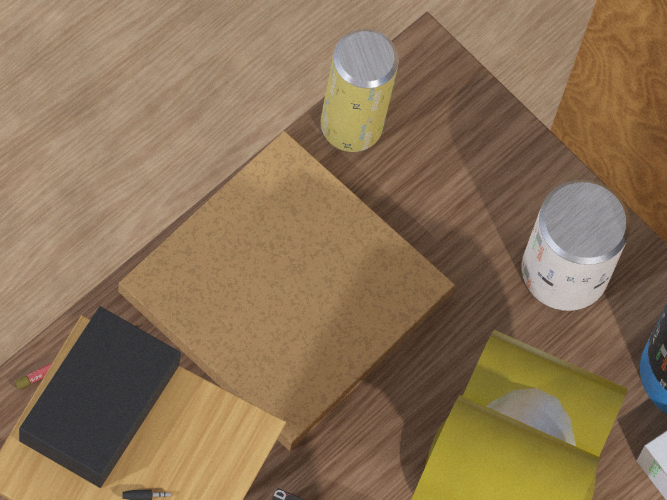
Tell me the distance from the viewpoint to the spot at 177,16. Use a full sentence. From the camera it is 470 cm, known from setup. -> The range from the camera to the spot at 177,16 is 470 cm.
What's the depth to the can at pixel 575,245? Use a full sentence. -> The range from the camera to the can at pixel 575,245 is 339 cm.
